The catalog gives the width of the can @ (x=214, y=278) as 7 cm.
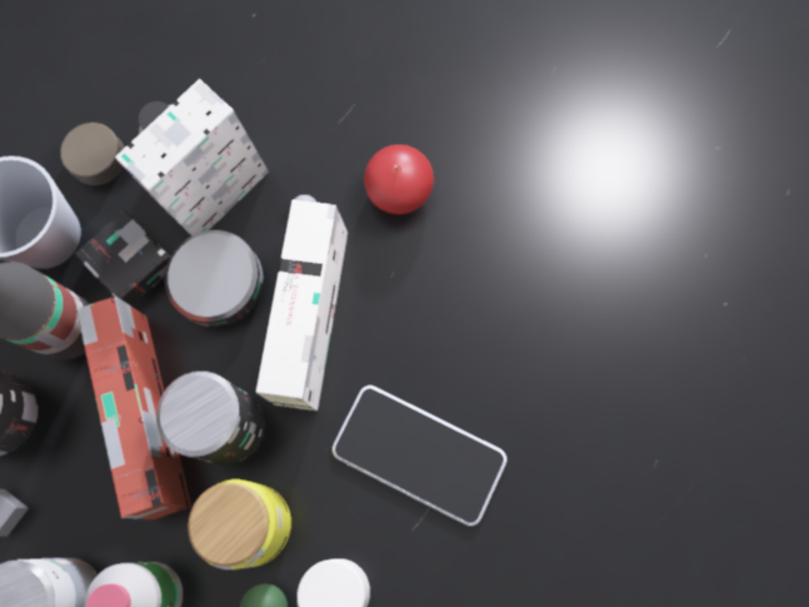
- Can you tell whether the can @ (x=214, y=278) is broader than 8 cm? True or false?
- false
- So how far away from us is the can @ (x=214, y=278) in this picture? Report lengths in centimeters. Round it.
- about 80 cm
